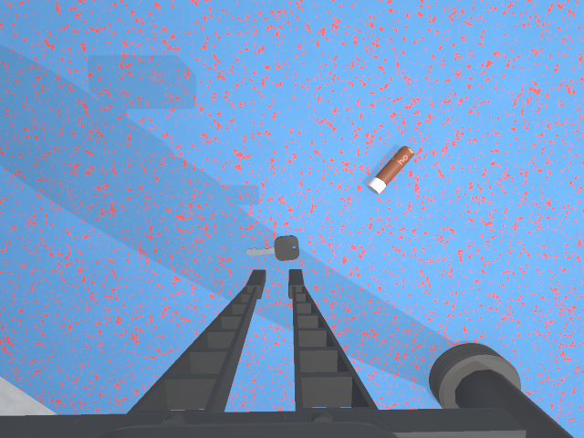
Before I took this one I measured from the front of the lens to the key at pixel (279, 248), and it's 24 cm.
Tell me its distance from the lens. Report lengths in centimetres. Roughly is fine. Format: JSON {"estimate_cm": 24}
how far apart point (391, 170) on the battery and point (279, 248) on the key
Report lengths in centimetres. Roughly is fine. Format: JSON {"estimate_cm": 15}
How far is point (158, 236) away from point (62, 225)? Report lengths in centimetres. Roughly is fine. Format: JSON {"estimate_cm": 11}
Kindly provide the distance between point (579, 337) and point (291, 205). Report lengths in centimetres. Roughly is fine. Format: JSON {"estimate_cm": 40}
